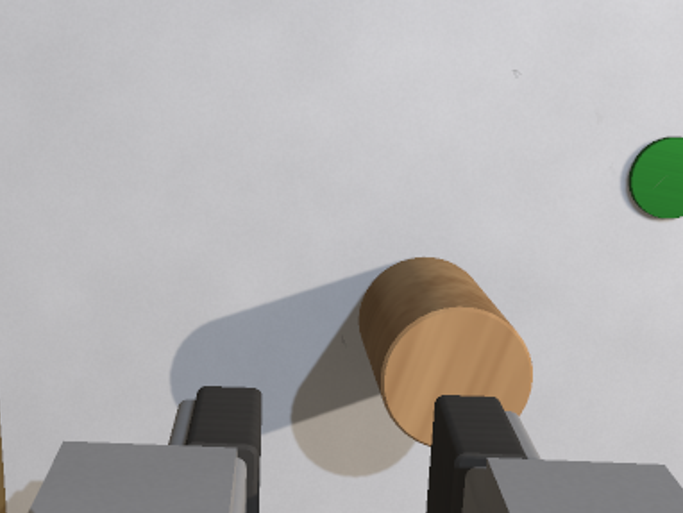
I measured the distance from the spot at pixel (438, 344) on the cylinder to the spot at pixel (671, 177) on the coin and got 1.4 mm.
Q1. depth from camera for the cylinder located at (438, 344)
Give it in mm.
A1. roughly 204 mm

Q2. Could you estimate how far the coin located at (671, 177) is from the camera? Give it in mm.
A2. roughly 242 mm

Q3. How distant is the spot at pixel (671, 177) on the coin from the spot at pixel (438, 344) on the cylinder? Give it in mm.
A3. I think there's been a mix-up: it looks like 79 mm, not 1.4 mm.

